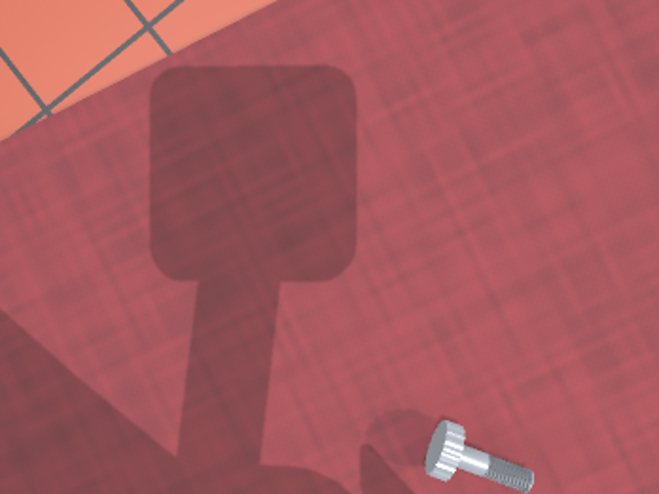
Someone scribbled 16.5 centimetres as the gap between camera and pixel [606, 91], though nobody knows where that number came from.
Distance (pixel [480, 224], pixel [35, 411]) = 12.9 centimetres
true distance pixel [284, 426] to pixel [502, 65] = 11 centimetres
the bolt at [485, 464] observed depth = 19.6 centimetres
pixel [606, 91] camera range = 20.7 centimetres
